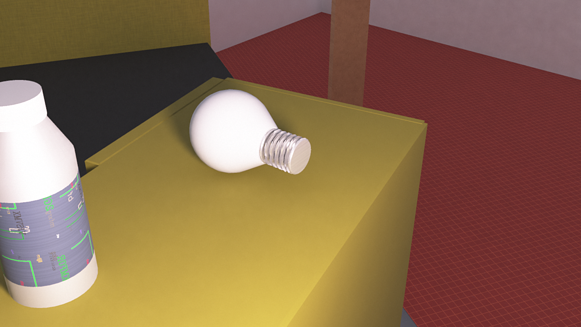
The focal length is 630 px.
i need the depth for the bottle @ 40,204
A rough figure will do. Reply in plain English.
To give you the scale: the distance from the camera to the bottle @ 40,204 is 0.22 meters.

From what you told me, 0.22 meters.

